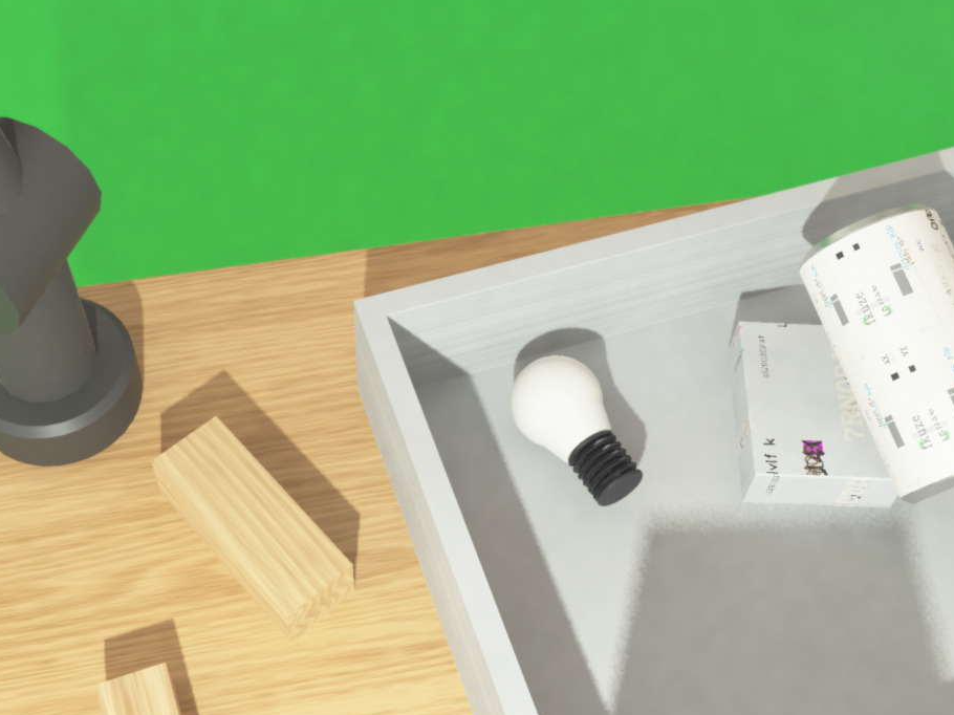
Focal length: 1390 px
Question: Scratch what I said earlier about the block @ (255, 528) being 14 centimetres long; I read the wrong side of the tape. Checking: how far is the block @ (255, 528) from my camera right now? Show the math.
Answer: True span: about 10.3 cm
Endpoints: (180, 440), (328, 611)
Apparent span = sqrt((328 - 180)^2 + (611 - 440)^2) = 226 px
Depth = focal length * true span / apparent span = 1390 * 10.3 / 226 = 63.3 cm
